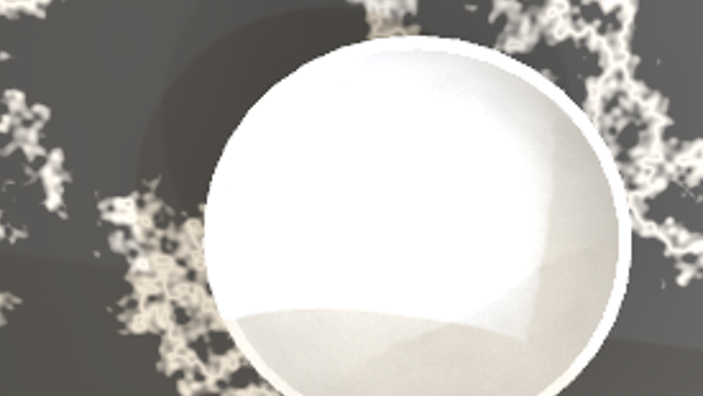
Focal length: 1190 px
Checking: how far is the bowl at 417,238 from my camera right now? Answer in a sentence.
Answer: The distance from the camera to the bowl at 417,238 is 31 centimetres.
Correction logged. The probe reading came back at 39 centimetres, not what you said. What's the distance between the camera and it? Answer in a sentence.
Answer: Relative to the camera, the bowl at 417,238 sits at a depth of 39 centimetres.
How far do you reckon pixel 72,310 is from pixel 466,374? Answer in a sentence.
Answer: Going straight from pixel 72,310 to pixel 466,374 covers 13.5 centimetres.
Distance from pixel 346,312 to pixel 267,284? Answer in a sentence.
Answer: The distance from pixel 267,284 to pixel 346,312 is 2.9 centimetres.
